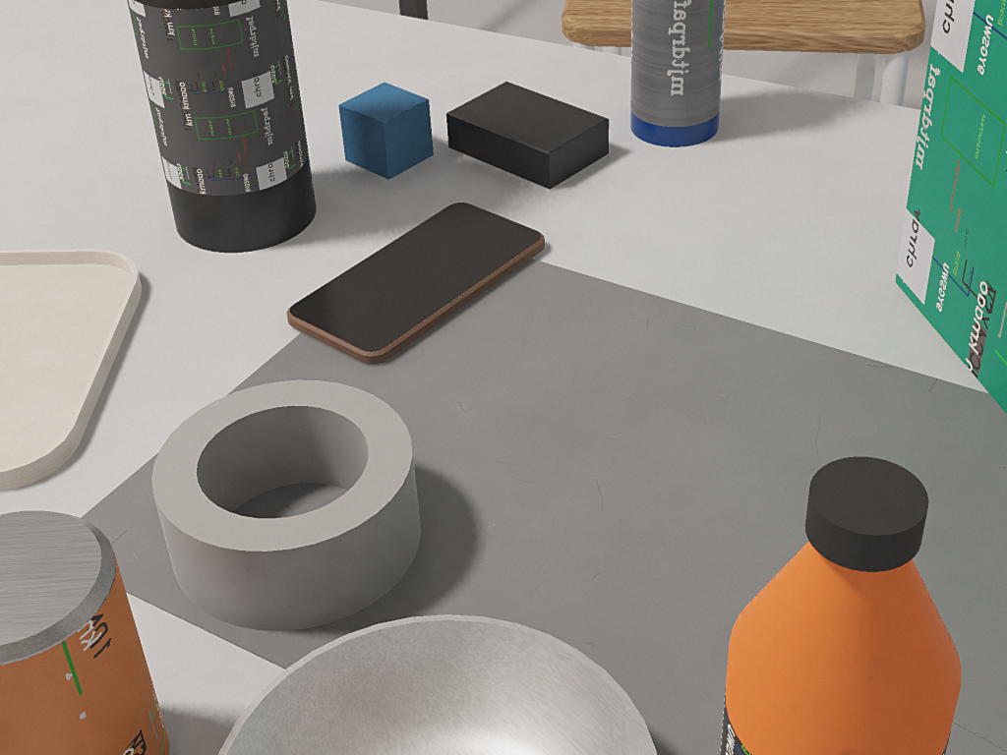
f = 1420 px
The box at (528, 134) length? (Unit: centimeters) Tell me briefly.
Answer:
10 centimeters.
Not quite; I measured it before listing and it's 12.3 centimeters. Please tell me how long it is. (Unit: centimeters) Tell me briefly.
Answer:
It's 12.3 centimeters long.
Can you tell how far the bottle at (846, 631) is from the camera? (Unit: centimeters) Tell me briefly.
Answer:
Depth: 45.8 centimeters.
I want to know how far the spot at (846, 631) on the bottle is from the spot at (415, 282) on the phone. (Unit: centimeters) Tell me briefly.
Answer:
Straight line: 58.1 centimeters.
